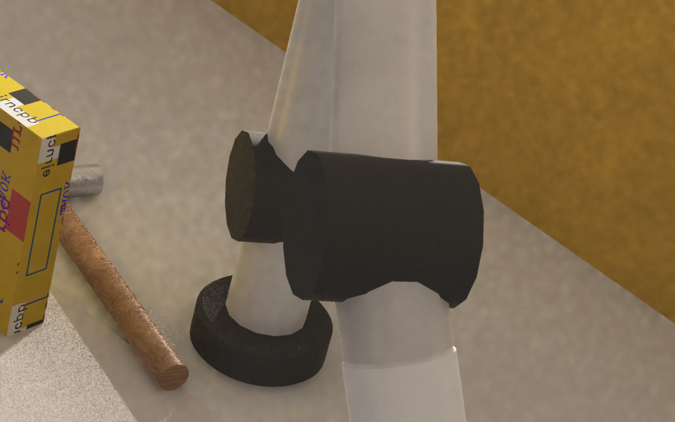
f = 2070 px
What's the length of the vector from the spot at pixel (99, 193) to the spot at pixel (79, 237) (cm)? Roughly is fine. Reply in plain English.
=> They're about 11 cm apart.
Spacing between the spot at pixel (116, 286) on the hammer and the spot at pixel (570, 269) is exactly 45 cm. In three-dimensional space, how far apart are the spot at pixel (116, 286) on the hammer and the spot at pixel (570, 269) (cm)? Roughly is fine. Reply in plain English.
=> 45 cm, as you mentioned.
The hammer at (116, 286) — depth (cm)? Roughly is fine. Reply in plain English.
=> It's 164 cm away.
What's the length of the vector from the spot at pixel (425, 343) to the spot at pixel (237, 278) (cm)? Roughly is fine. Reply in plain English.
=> I get 47 cm.
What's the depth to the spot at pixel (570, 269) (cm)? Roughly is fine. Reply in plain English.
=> It's 187 cm away.
